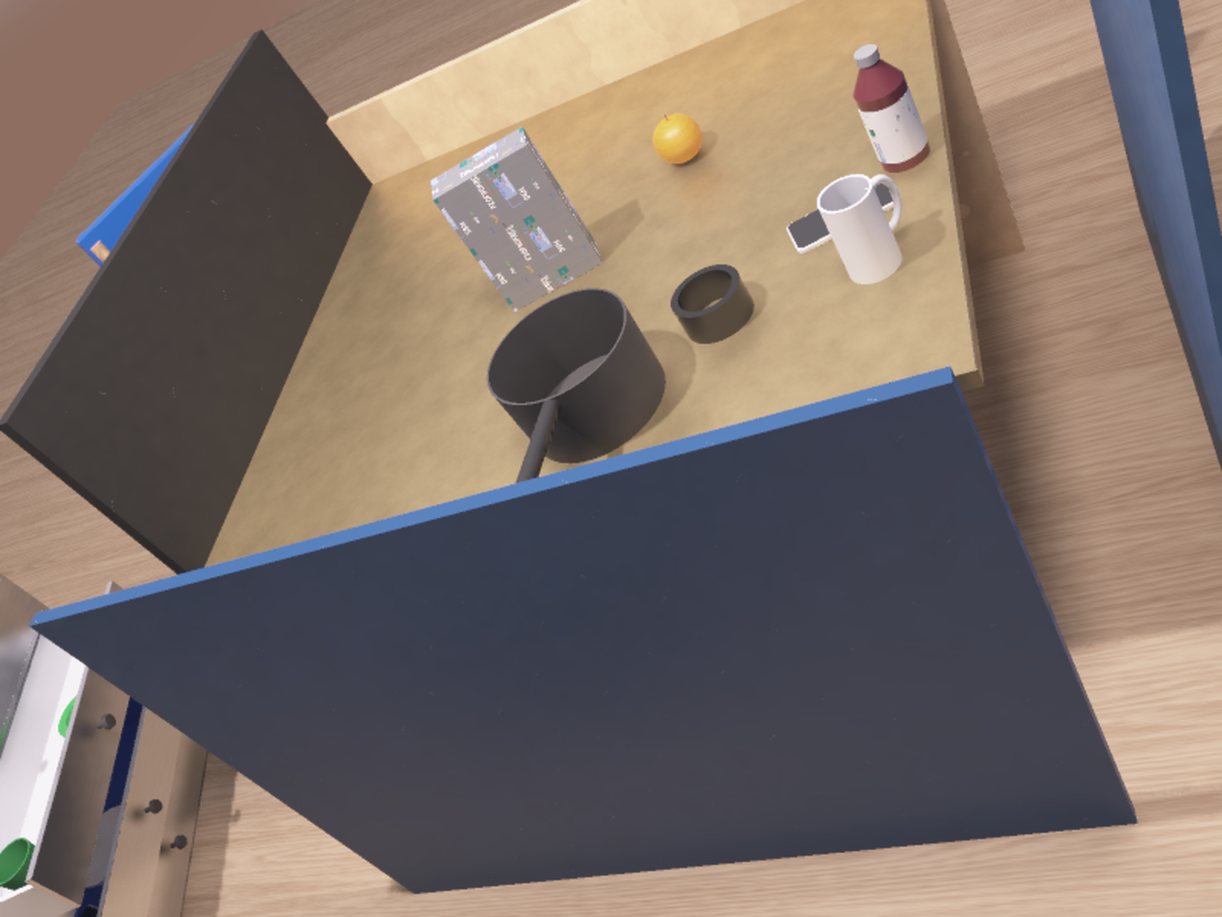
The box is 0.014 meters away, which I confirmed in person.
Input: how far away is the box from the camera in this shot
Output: I think there's been a mix-up: it looks like 1.66 meters, not 0.014 meters.
